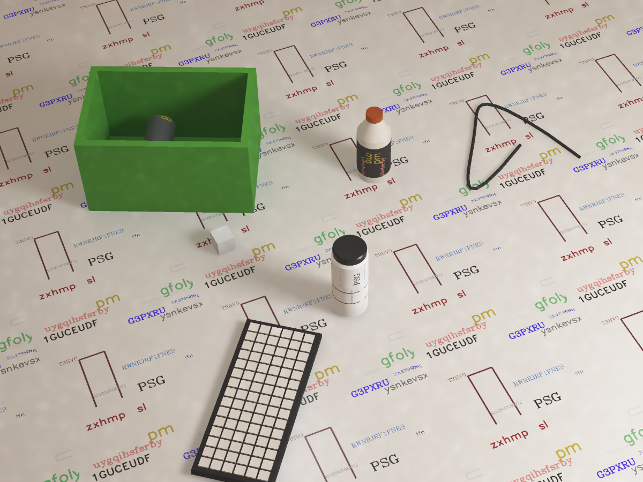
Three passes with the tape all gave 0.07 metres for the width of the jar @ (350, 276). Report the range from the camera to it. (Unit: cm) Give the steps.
Real size ≈ 7.0 cm (as stated)
Opposite edges: (331, 275), (367, 275)
Size in the image = 367 - 331 = 36 px
Focal length ≈ 1330 px
Distance = focal length × real size / size in the image = 1330 × 7.0 / 36 = 258.6 cm
